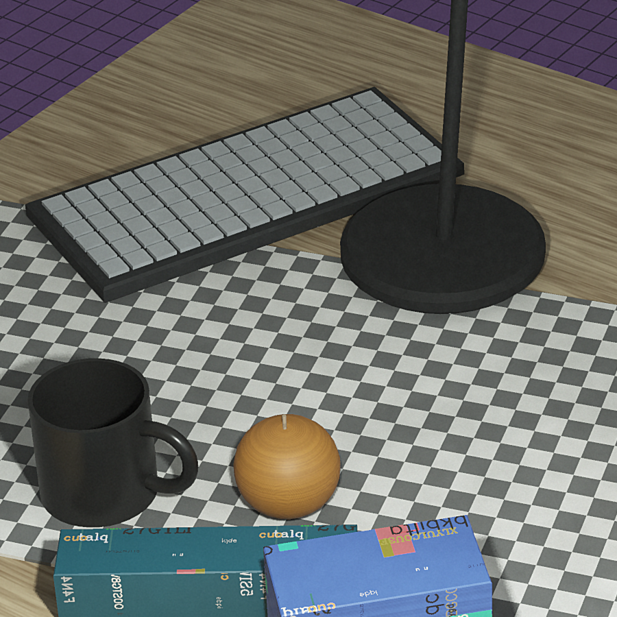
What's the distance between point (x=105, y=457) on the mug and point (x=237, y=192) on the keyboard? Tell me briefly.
Straight line: 0.36 m.
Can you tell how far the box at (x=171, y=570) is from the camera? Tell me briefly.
1.61 m, roughly.
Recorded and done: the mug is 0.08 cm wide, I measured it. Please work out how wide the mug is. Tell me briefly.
About 0.08 m, going by the photo. Is 0.08 cm a typo?
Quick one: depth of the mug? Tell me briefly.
About 1.67 m from the camera.
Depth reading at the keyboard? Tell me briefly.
It's roughly 1.97 m from the lens.
